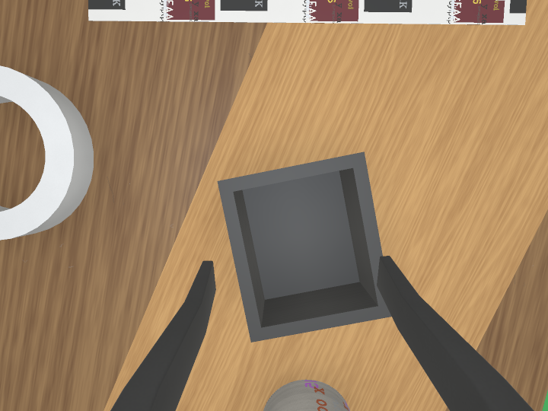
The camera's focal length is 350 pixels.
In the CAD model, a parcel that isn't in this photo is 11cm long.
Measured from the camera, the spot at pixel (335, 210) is 24.4cm away.
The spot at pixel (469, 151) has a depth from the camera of 24.2cm.
